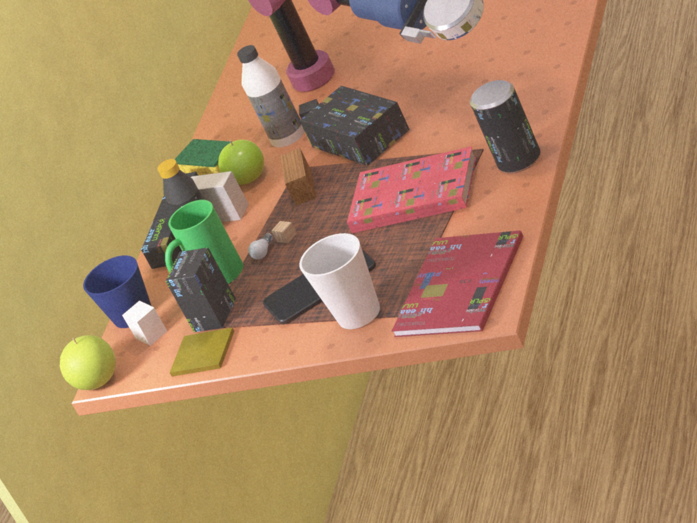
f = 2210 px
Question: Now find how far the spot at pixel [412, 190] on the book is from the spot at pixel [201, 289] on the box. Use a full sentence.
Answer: From the spot at pixel [201, 289] on the box to the spot at pixel [412, 190] on the book it is 0.34 metres.

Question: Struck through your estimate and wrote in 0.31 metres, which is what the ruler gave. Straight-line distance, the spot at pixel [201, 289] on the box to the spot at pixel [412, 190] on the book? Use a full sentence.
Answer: Going straight from the spot at pixel [201, 289] on the box to the spot at pixel [412, 190] on the book covers 0.31 metres.

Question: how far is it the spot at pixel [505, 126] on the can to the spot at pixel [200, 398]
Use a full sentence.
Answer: Measured point to point, the spot at pixel [505, 126] on the can and the spot at pixel [200, 398] are 0.9 metres apart.

